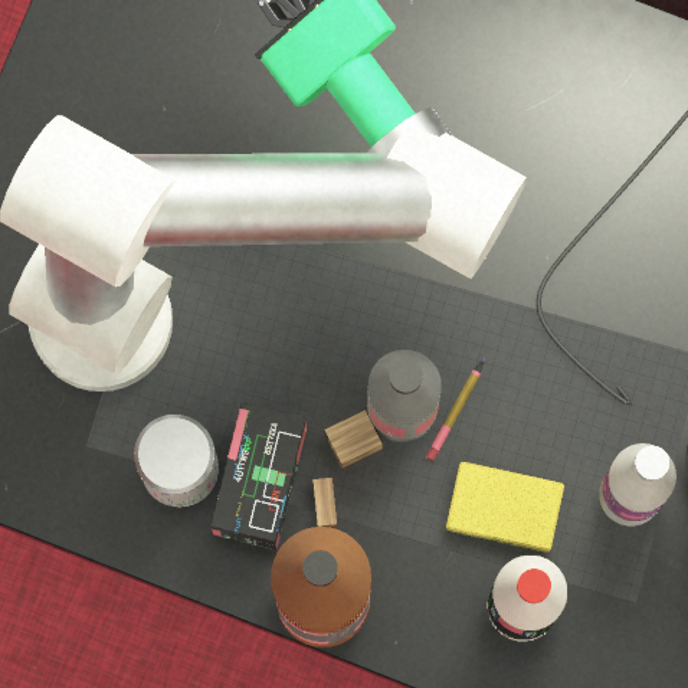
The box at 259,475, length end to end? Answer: 0.13 metres
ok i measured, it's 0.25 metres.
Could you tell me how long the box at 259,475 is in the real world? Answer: 0.25 metres
